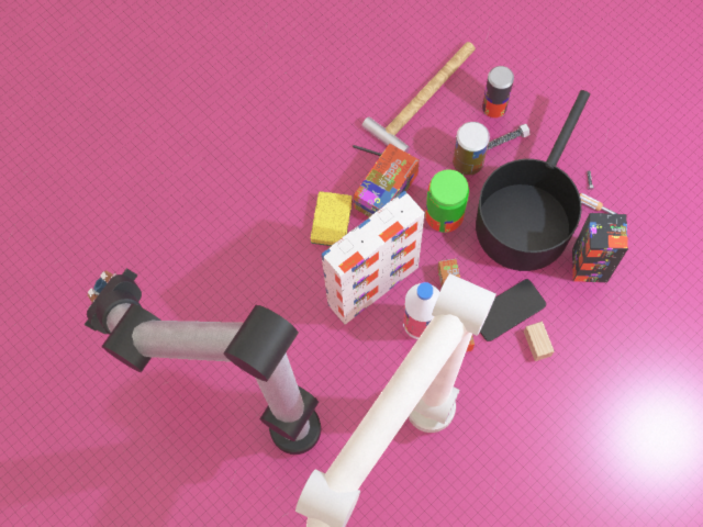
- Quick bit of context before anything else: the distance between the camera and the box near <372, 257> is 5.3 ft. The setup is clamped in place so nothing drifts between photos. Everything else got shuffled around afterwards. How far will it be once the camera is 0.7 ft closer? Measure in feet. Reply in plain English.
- That would be 4.6 ft.
